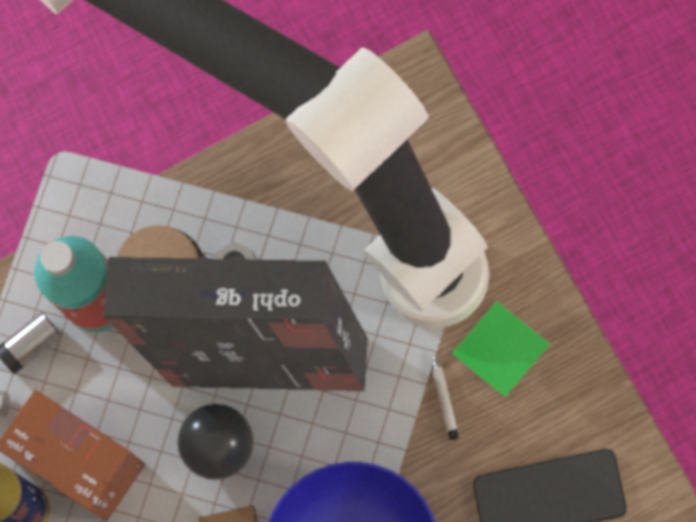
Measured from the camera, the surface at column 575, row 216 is 3.2 meters away.
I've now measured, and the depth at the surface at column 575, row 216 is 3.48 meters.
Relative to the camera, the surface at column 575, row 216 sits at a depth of 3.48 meters.
